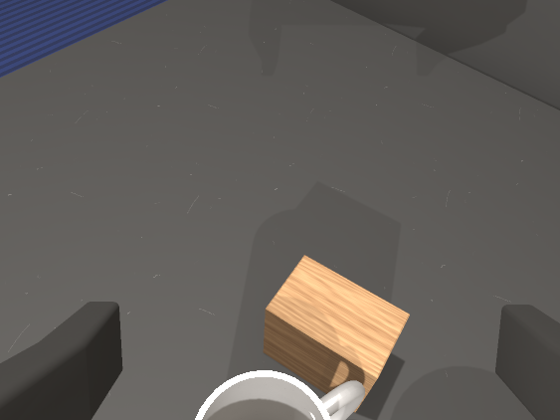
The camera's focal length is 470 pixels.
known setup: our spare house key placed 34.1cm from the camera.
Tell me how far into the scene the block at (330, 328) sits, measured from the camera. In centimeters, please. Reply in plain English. The camera is separated from the block at (330, 328) by 28.6cm.
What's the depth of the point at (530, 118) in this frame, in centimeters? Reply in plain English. The point at (530, 118) sits 53.3cm from the camera.
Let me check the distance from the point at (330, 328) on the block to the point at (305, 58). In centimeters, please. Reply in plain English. Straight-line distance, the point at (330, 328) on the block to the point at (305, 58): 39.6cm.
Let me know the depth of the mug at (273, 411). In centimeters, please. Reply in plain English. Relative to the camera, the mug at (273, 411) sits at a depth of 28.2cm.
